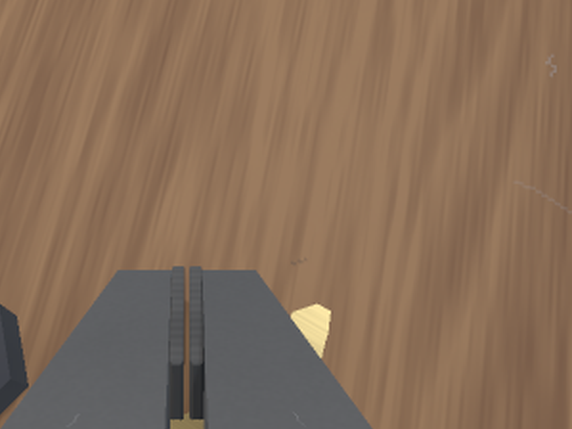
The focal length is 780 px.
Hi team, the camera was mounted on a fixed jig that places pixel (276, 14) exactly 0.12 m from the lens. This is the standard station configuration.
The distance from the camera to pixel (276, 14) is 0.12 m.
